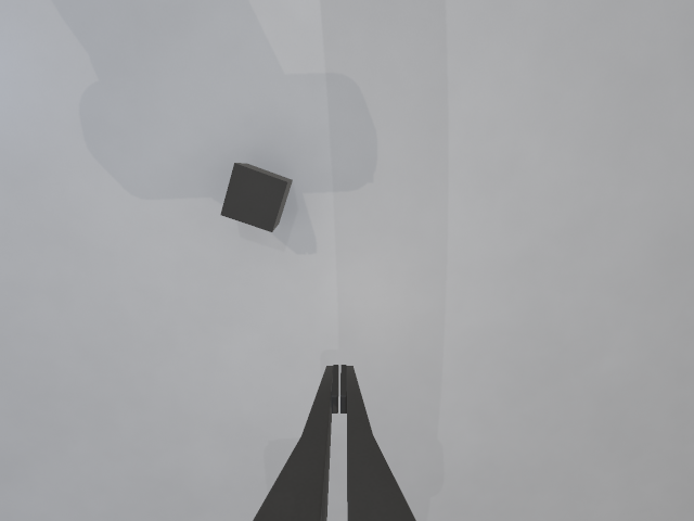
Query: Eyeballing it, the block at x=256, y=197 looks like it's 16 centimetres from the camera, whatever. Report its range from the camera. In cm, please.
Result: 17.6
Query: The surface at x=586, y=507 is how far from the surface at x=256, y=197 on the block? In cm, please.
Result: 37.3
